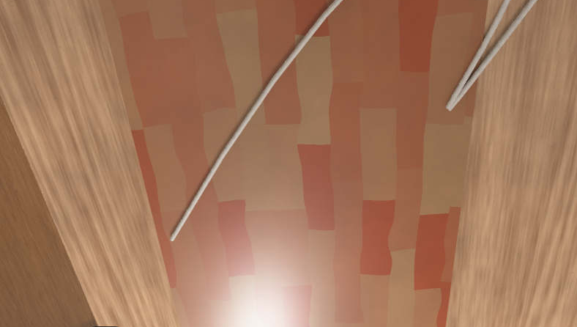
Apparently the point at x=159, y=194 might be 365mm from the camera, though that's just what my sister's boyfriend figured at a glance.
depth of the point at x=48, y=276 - 1350mm
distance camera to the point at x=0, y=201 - 1225mm
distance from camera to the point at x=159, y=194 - 319mm
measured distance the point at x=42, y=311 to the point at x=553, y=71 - 1591mm
